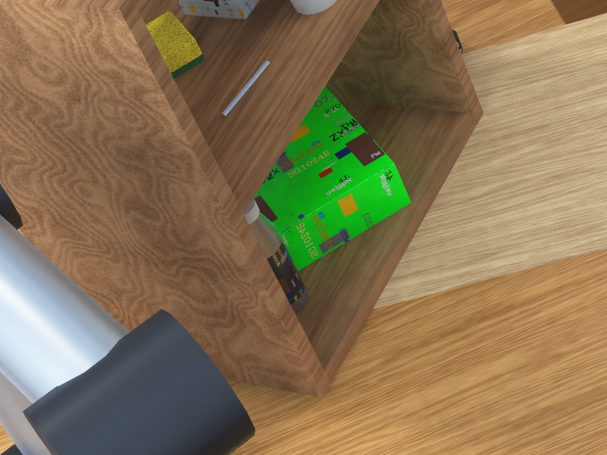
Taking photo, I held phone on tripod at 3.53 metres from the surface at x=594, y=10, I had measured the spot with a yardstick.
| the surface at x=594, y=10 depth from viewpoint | 3.53 metres |
